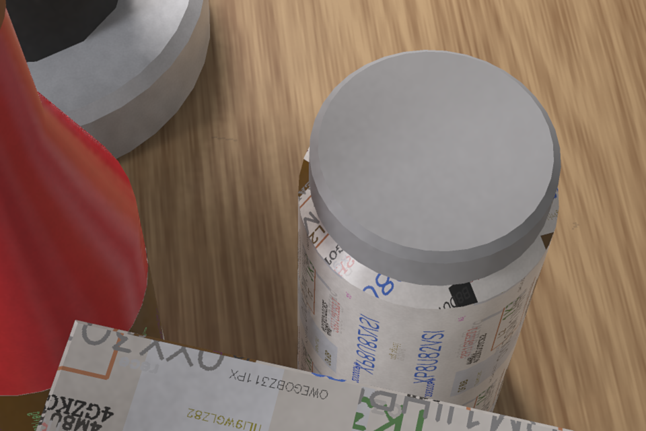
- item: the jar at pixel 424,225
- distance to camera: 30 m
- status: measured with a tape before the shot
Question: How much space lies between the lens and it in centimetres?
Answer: 30 m can't be right. It looks like about 30.5 cm.

